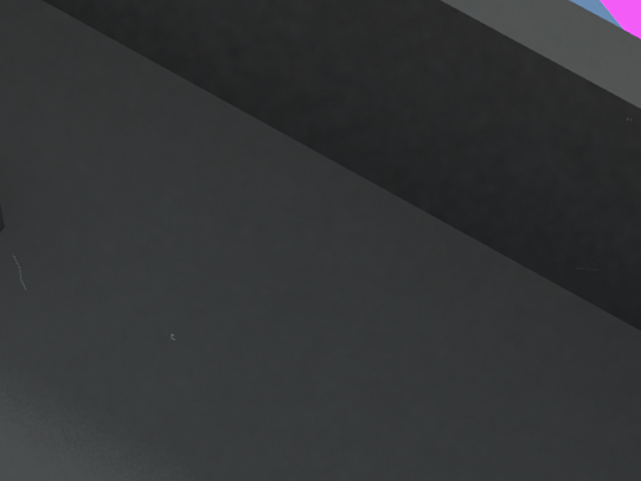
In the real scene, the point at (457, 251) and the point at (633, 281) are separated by 4.8 cm, point to point.
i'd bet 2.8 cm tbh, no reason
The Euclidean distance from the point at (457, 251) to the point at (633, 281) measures 4.8 cm.
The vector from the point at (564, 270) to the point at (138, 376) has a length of 9.5 cm.
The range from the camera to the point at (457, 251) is 102.9 cm.
